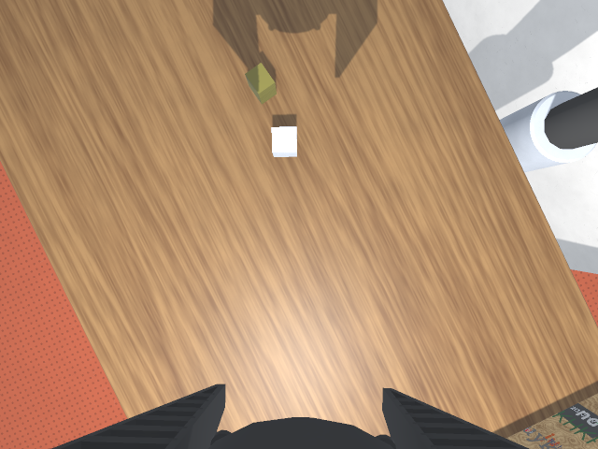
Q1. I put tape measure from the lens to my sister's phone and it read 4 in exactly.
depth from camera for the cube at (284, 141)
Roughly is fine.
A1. About 15 in.

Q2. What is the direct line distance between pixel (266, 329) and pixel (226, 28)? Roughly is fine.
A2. About 15 in.

